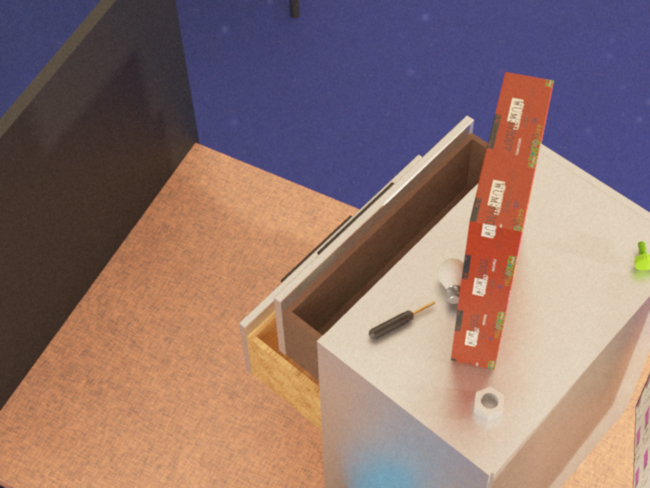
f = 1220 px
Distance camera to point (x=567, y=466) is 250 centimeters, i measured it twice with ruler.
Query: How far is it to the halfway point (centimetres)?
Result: 125 cm
